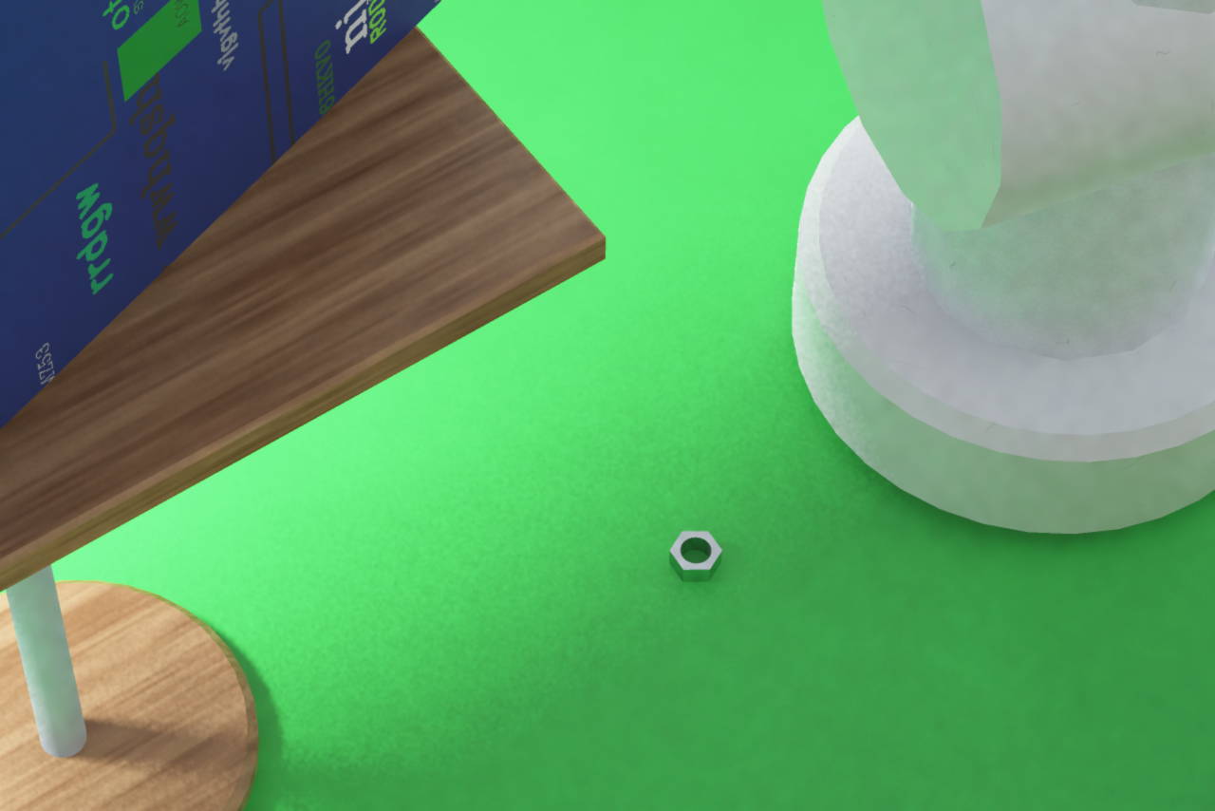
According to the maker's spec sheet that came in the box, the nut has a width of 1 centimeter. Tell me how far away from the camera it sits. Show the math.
Actual size ≈ 1.0 cm, as given
Endpoints: (669, 556), (720, 556)
Apparent size = 720 − 669 = 51 px
Focal length ≈ 3490 px
Distance from the camera = focal length × actual size ÷ apparent size = 3490 × 1.0 ÷ 51 = 68.4 cm
